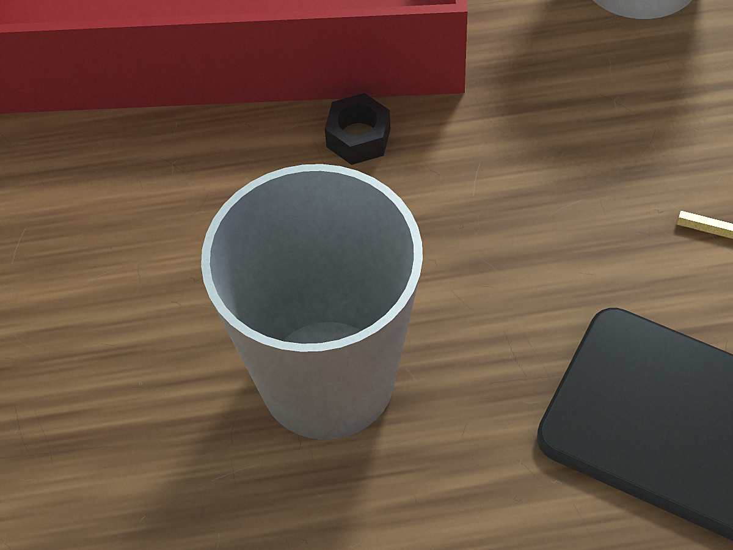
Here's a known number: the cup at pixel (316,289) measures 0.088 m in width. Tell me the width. 0.088 m
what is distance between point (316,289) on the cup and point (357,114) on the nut 0.125 m
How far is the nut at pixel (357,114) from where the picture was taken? 0.769 m
